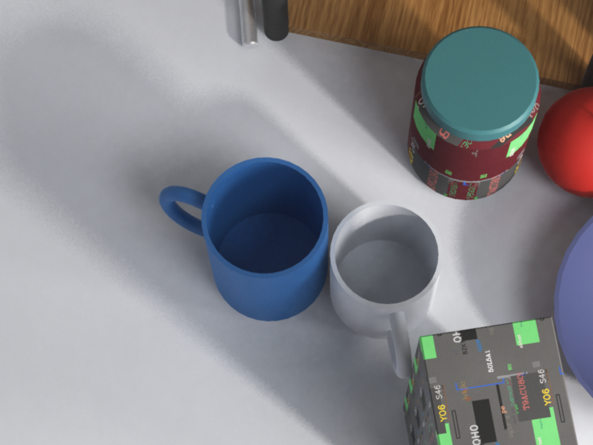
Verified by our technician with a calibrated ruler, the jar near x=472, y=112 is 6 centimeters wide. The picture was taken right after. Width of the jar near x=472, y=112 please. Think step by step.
Physical size ≈ 6.0 cm (from the question)
There's nothing to calculate: the width is 6.0 cm.
